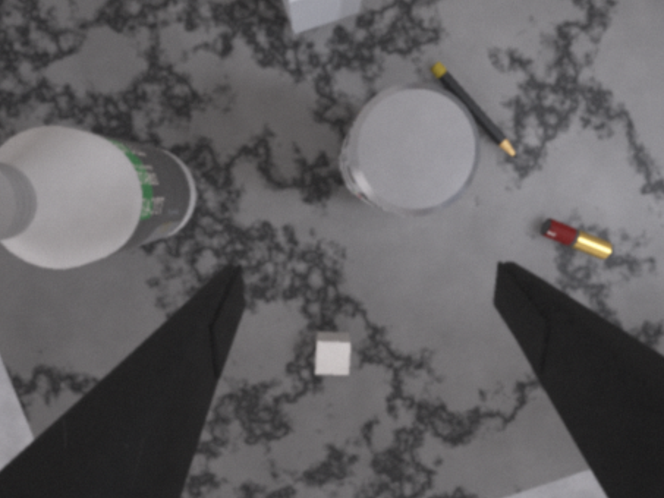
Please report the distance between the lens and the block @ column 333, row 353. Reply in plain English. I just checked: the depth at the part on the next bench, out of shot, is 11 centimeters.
The block @ column 333, row 353 is at a depth of 35.1 centimeters.
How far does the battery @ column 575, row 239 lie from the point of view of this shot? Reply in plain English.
Relative to the camera, the battery @ column 575, row 239 sits at a depth of 35.4 centimeters.
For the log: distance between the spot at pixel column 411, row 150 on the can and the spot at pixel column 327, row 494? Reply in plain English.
The segment joining the spot at pixel column 411, row 150 on the can and the spot at pixel column 327, row 494 has a length of 28.8 centimeters.
